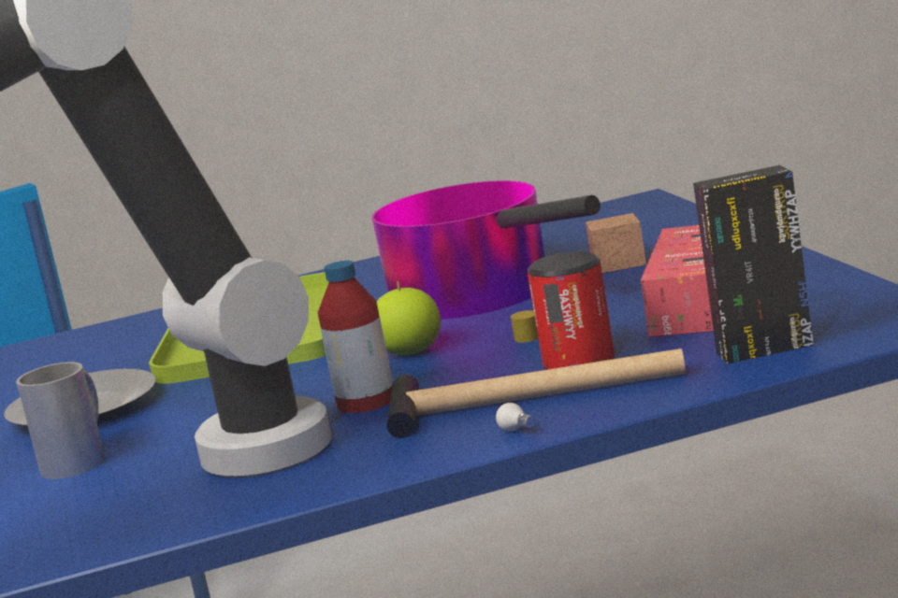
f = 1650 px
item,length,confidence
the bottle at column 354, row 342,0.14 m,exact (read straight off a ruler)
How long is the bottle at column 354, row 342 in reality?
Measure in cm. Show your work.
Real span = 14.0 cm (your figure)
So the length is 14.0 cm.
